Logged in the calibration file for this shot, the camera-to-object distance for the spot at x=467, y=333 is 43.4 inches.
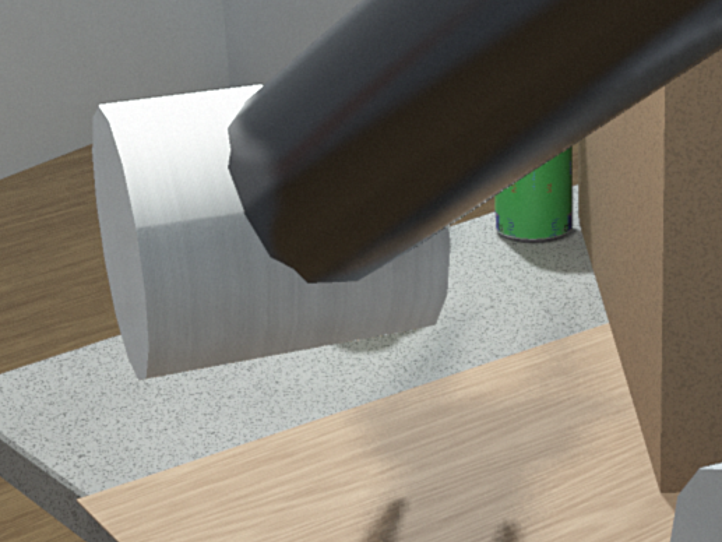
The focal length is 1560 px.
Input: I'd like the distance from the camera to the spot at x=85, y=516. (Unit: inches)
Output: approx. 36.3 inches
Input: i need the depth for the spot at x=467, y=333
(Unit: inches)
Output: 43.4 inches
